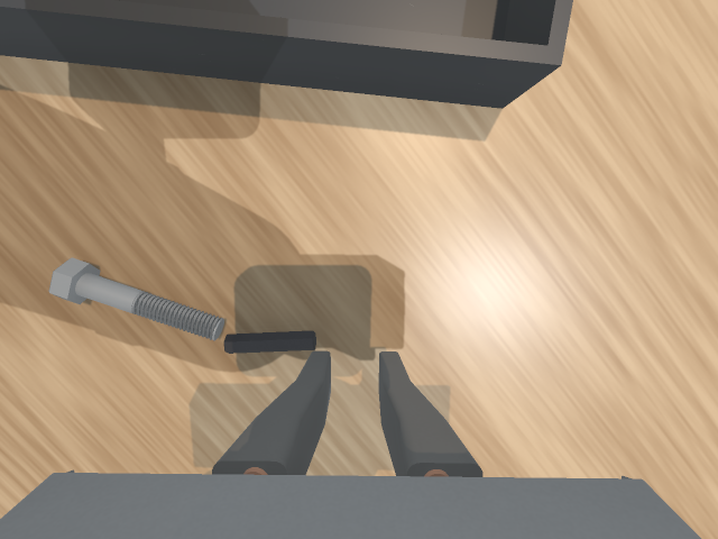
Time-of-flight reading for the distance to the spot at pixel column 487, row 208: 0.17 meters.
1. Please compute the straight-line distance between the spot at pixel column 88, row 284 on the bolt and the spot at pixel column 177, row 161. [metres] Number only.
0.067
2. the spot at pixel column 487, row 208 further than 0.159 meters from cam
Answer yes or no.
Yes.
